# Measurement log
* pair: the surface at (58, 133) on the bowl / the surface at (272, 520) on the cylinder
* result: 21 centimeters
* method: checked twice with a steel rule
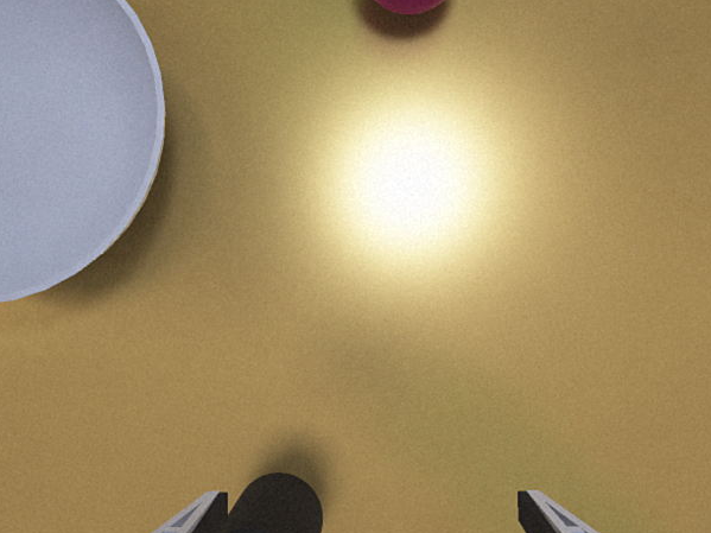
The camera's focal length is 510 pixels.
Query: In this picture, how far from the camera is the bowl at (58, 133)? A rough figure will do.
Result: 25 centimeters
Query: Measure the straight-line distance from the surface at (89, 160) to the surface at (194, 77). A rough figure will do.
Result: 7 centimeters
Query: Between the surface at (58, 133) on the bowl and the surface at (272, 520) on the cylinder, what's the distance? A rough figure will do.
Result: 21 centimeters
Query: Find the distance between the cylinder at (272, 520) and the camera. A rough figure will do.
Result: 19 centimeters
